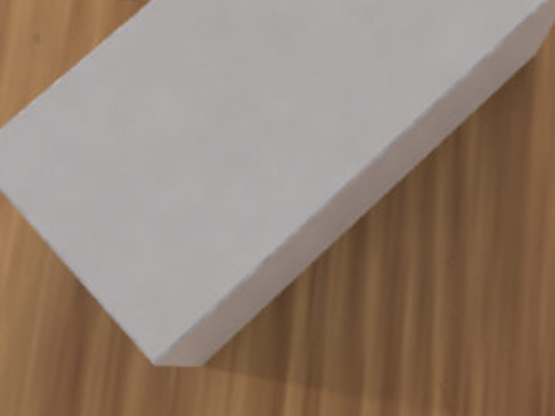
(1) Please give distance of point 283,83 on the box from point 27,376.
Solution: 12.7 centimetres
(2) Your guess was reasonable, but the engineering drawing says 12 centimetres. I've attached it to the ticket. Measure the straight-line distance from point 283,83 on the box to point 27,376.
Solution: 12 centimetres
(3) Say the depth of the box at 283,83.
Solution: 22.3 centimetres
